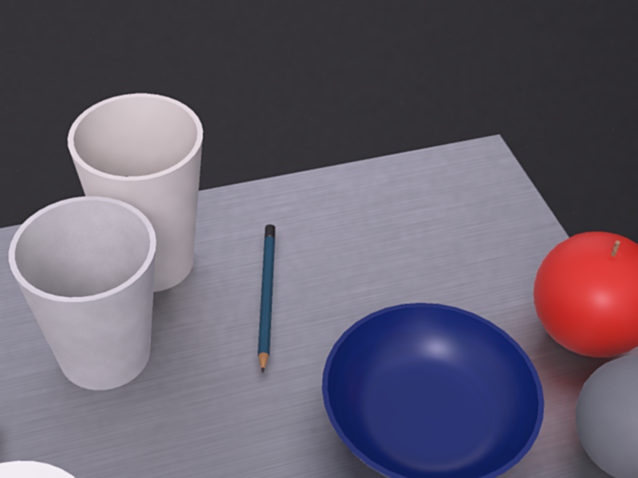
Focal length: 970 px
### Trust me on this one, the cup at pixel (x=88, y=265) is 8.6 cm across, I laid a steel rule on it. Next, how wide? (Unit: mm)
86 mm

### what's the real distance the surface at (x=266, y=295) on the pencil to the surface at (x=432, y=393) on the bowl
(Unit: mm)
148 mm

